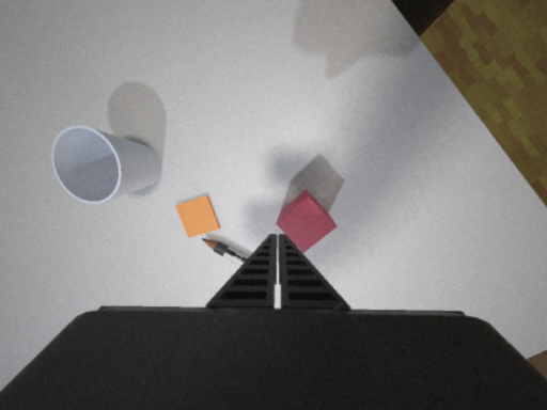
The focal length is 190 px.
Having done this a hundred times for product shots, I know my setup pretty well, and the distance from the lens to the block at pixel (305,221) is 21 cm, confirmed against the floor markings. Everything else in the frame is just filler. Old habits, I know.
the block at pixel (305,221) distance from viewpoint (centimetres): 21
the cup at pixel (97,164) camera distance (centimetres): 25
